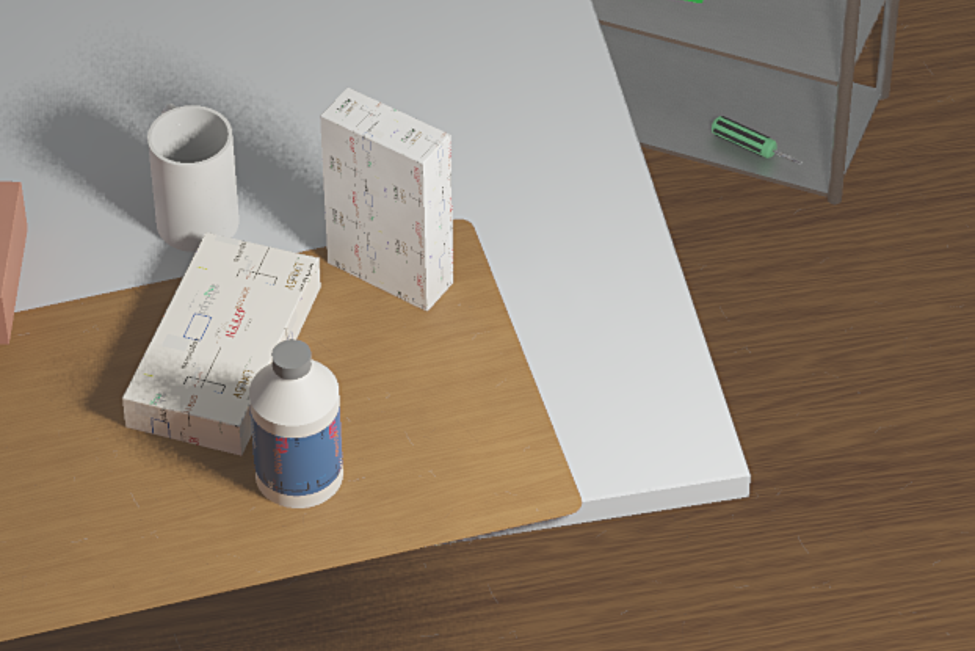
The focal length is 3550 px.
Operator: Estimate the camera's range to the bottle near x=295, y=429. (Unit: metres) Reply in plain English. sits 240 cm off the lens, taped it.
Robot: It's 2.4m, as stated.
